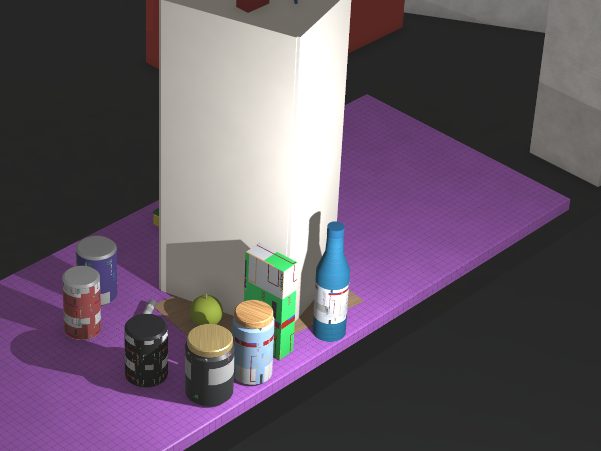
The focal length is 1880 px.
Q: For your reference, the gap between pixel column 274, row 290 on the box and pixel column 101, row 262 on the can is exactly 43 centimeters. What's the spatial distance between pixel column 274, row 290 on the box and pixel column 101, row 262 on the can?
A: Straight line: 43 centimeters.
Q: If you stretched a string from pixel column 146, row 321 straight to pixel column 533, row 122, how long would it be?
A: I get 300 centimeters.
